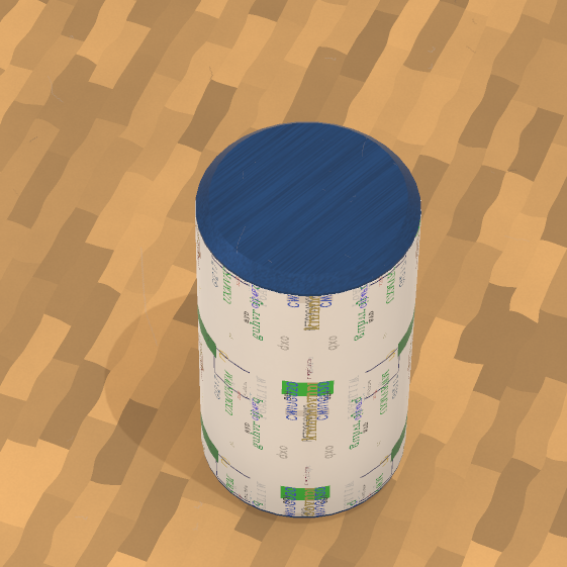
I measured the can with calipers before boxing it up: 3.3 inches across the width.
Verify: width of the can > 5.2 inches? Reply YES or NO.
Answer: NO
